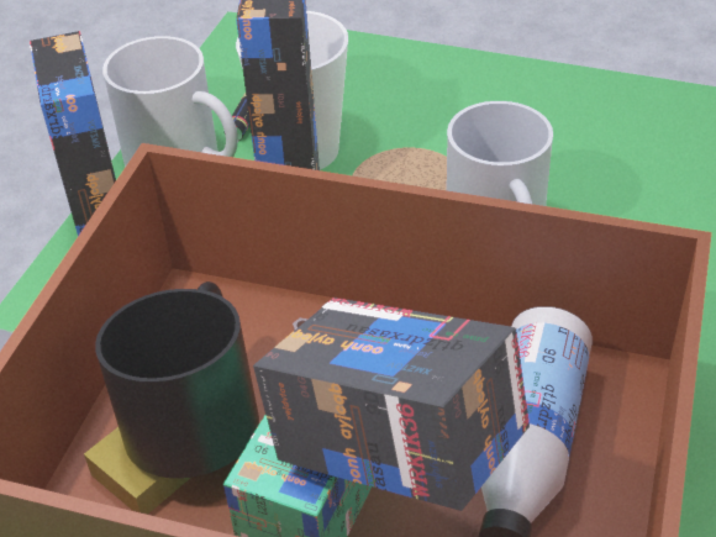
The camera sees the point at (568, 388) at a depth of 0.735 m.
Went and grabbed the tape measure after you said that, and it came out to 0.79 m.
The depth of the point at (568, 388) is 0.79 m.
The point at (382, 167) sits 1.051 m from the camera.
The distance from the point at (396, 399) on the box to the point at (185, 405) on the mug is 0.174 m.
